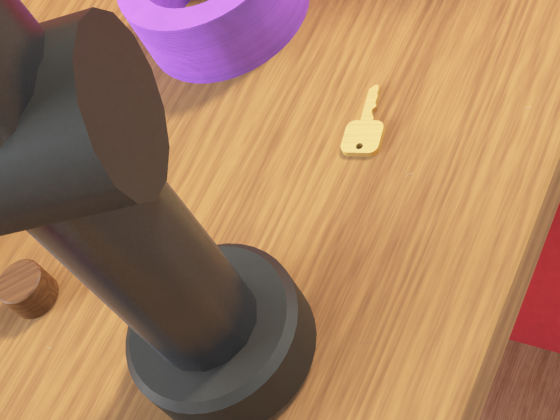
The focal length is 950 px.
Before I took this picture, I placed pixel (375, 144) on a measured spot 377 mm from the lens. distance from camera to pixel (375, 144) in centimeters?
37.7
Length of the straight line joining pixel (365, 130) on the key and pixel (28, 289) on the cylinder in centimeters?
15.1
